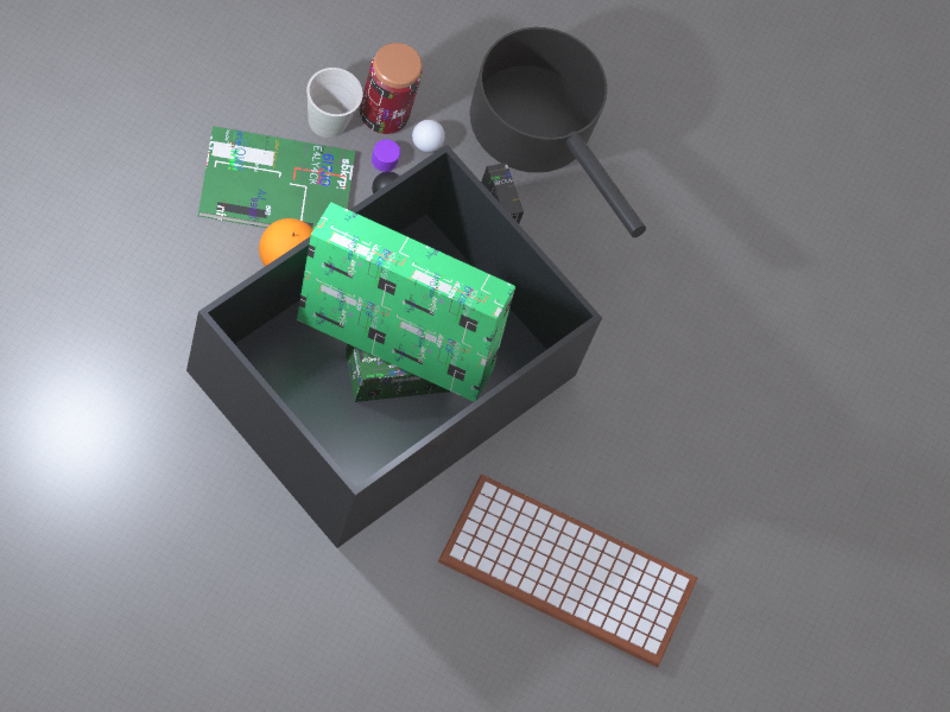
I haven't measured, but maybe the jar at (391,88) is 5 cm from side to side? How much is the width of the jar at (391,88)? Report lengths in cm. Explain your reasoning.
Distance from the camera ≈ 408.9 cm
Endpoints: (367, 81), (415, 95)
Apparent span = √((415 - 367)² + (95 - 81)²) = 50 px
Focal length ≈ 3170 px
Physical span = distance from the camera × apparent span / focal length = 408.9 × 50 / 3170 = 6.4 cm
